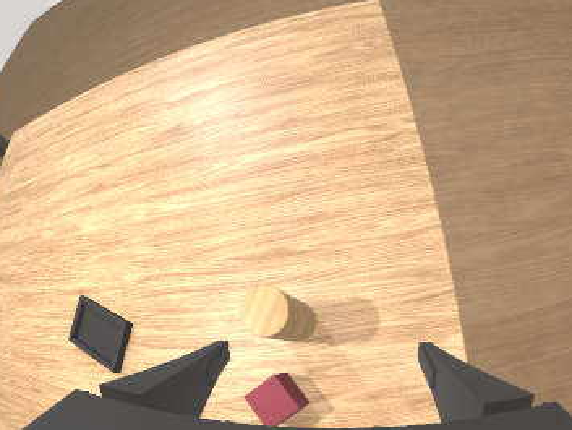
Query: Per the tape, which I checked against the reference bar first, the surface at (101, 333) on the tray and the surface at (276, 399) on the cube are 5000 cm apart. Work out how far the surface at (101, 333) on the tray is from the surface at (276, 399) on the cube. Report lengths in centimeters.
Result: It looks closer to 27.3 cm, so I'd double-check that 5000 cm.
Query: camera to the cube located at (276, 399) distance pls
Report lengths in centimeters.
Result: 28.8 cm
